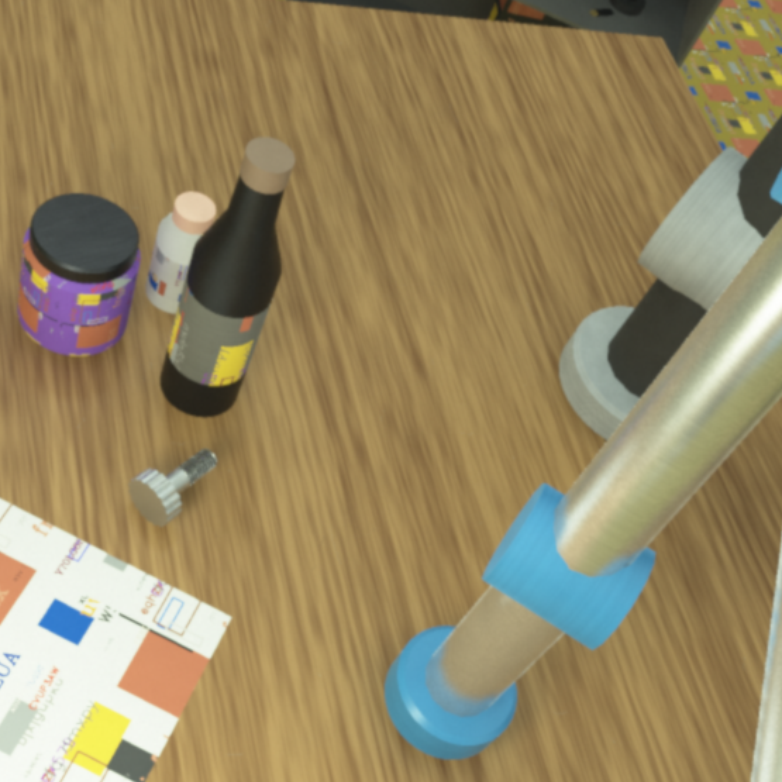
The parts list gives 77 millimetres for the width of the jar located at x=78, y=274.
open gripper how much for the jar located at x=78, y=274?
77 millimetres

